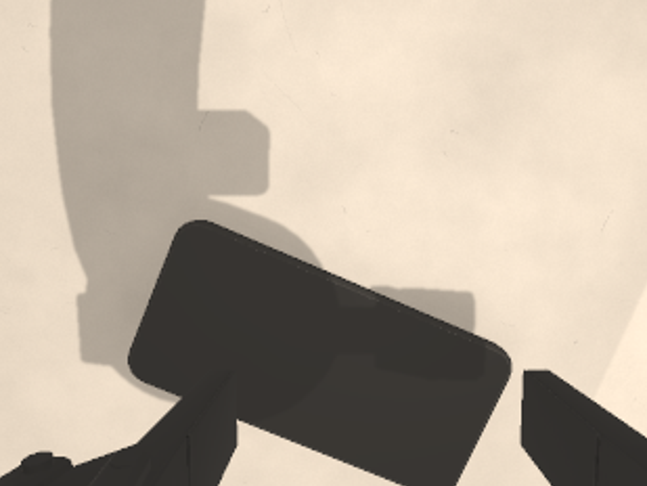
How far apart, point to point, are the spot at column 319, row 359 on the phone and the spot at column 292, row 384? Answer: 0.6 inches.
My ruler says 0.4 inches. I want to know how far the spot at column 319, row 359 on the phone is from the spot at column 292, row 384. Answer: 0.4 inches.
